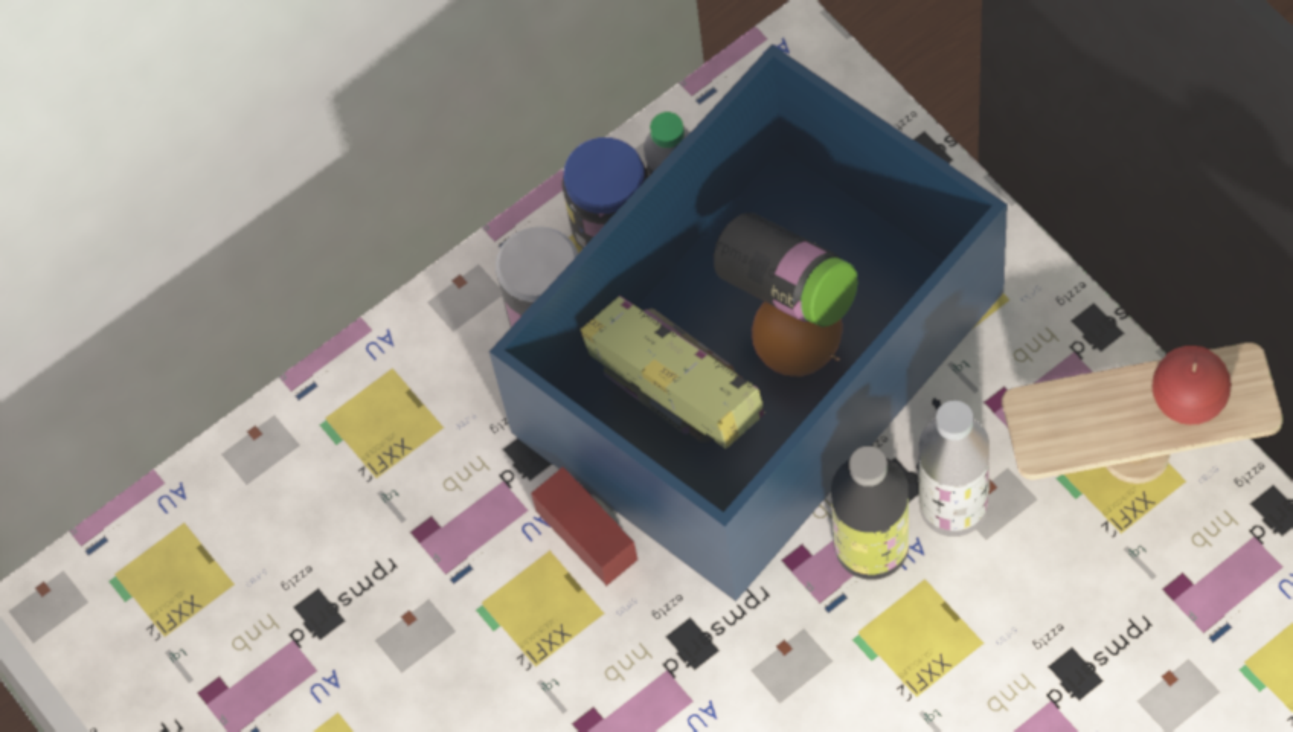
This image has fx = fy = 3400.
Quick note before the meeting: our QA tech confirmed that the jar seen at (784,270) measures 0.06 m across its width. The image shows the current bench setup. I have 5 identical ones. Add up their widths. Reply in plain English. That would be 0.3 m.
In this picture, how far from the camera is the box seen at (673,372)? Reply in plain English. That's 2.75 m.
